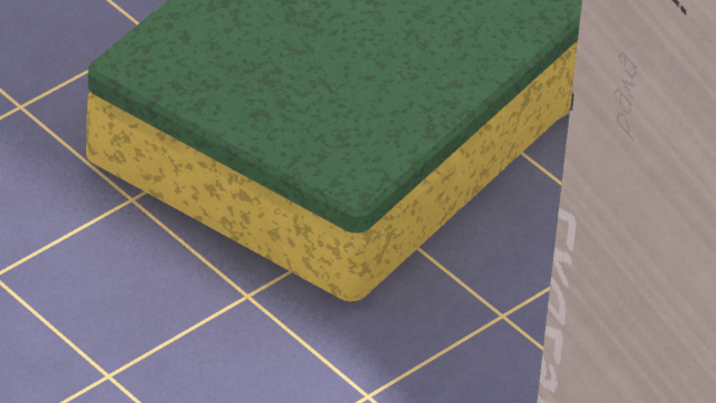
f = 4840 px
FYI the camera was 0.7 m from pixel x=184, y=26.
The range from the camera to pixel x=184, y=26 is 0.7 m.
